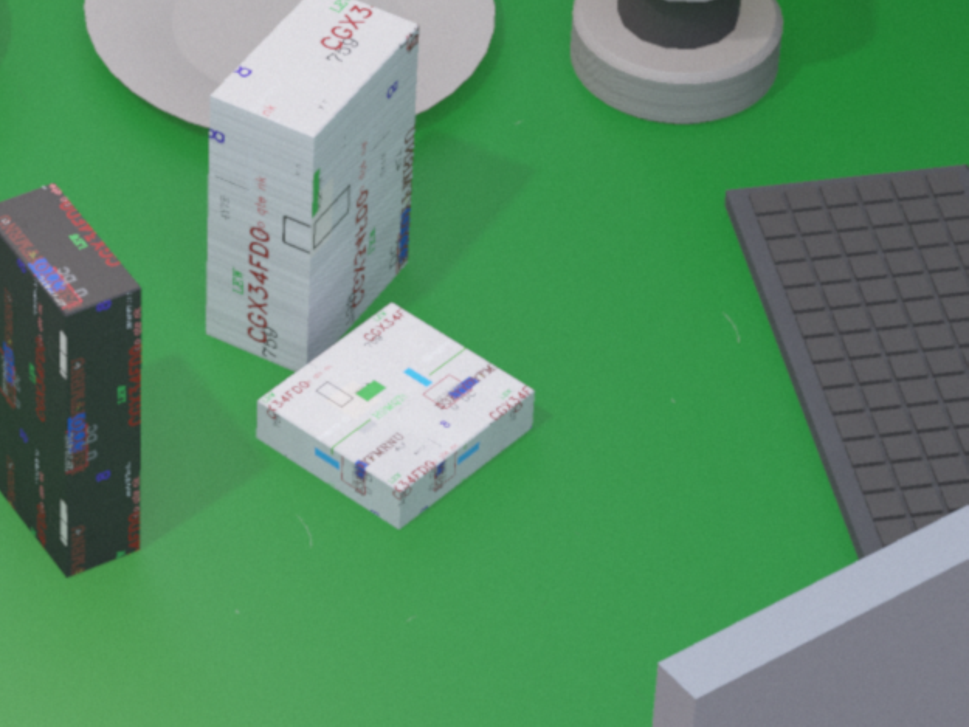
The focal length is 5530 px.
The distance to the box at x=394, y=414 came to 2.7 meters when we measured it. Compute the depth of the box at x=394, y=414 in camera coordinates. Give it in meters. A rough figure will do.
2.7 meters from the camera.
